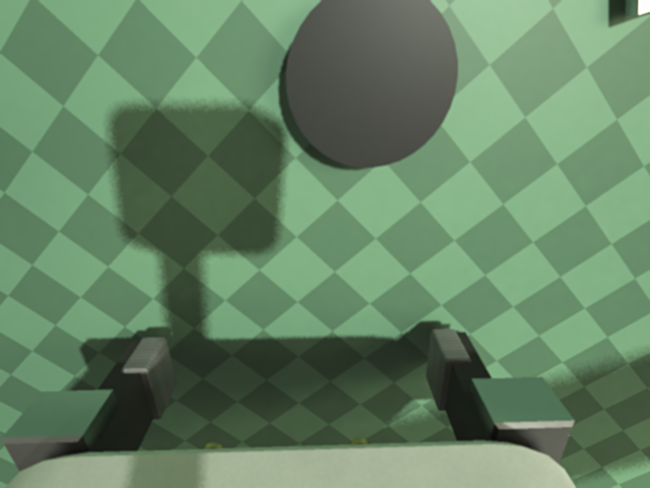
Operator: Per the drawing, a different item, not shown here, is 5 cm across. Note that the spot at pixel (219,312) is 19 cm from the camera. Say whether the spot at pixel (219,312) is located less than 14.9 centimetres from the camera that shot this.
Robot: no
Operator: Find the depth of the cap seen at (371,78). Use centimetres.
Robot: 12.6 centimetres
